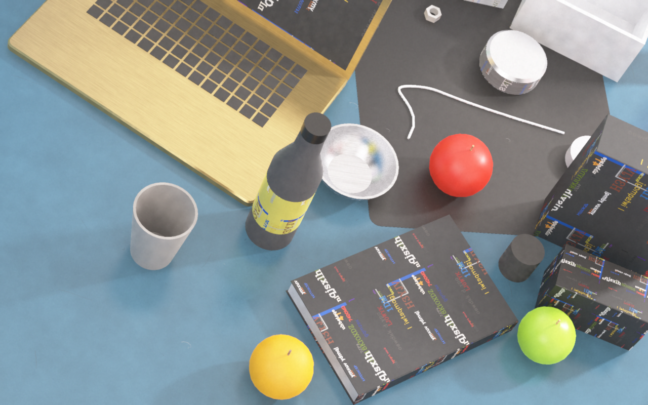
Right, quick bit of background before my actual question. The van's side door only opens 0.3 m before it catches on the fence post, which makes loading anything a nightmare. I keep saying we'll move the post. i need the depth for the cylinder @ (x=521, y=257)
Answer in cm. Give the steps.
Physical size ~ 6.1 cm
Endpoints: (505, 278), (536, 238)
Size in pixels = sqrt((536 - 505)**2 + (278 - 238)**2) = 51 px
Focal length ~ 1590 px
Distance from the camera = focal length * physical size / size in pixels = 1590 * 6.1 / 51 = 190.2 cm
